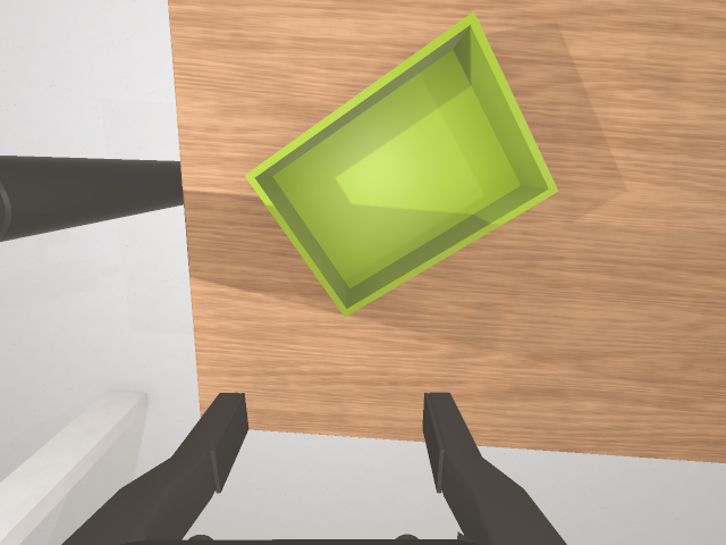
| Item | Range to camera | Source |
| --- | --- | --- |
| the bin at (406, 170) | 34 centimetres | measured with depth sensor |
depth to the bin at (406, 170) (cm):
34
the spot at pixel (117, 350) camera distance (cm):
141
